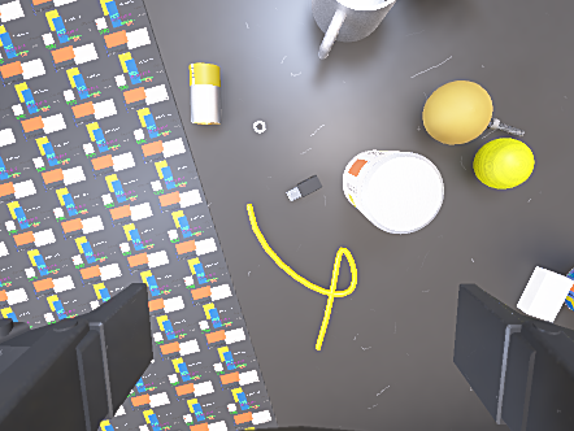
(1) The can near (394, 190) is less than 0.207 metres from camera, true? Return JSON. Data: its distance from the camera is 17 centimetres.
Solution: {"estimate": true}
